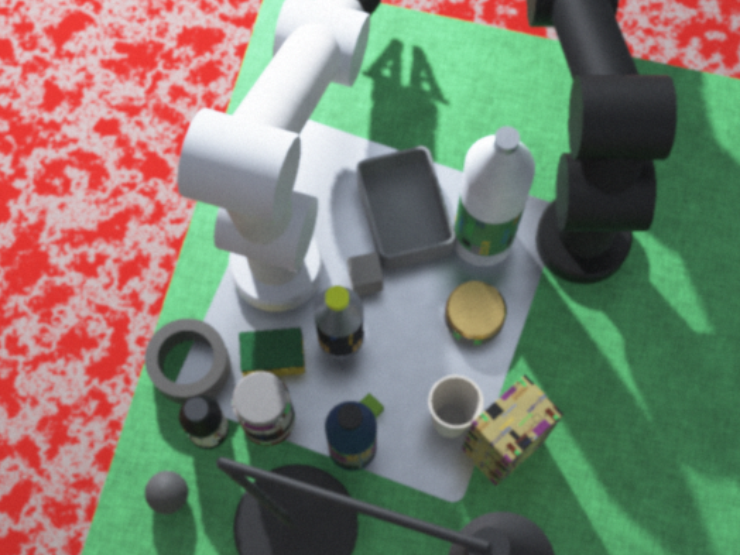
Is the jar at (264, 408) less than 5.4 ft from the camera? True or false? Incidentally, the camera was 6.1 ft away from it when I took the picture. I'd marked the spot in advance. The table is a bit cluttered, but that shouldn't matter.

False.

